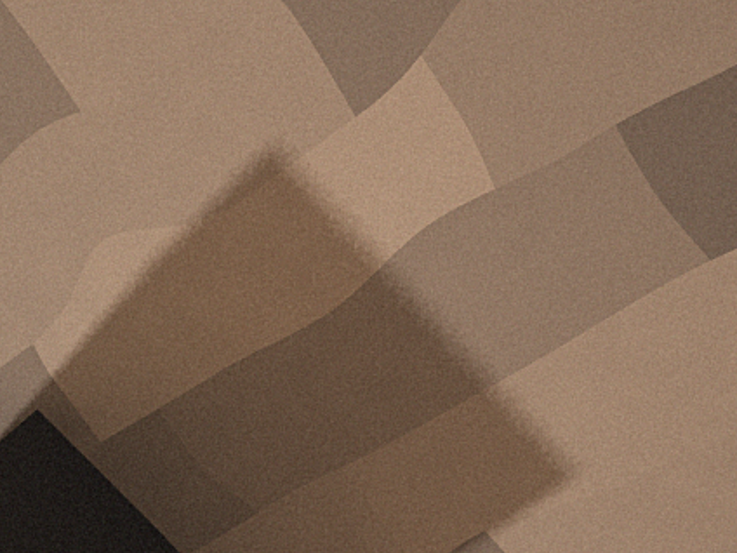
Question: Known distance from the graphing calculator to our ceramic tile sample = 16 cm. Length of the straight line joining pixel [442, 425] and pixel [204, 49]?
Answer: 11.5 cm

